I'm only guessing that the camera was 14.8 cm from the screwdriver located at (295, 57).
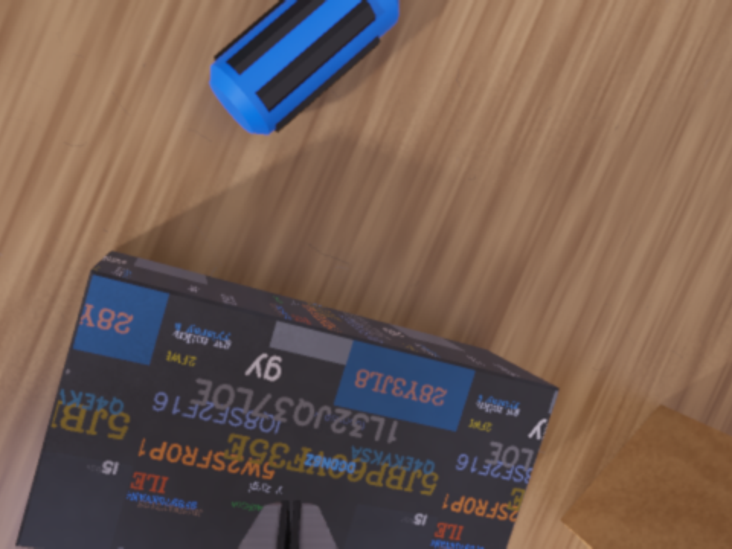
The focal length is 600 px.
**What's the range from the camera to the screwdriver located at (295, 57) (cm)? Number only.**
14

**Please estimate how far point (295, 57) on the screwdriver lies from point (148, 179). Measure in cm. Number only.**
5

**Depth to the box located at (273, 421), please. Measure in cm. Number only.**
13.3

